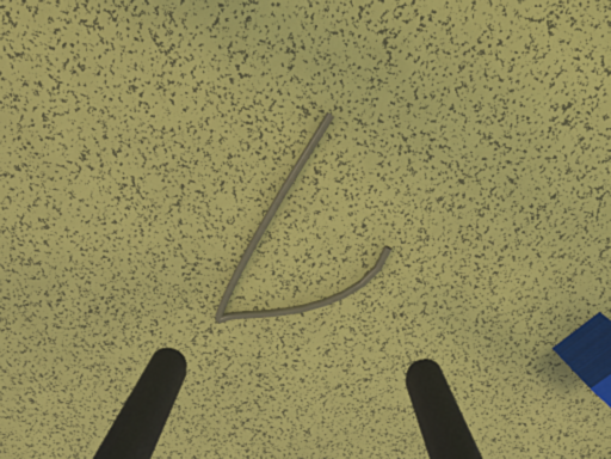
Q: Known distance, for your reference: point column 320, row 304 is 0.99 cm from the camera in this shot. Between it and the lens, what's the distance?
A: It looks closer to 31.2 cm, so I'd double-check that 0.99 cm.
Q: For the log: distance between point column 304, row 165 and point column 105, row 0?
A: 15.7 cm.
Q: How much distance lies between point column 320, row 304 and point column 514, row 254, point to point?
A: 15.3 cm.
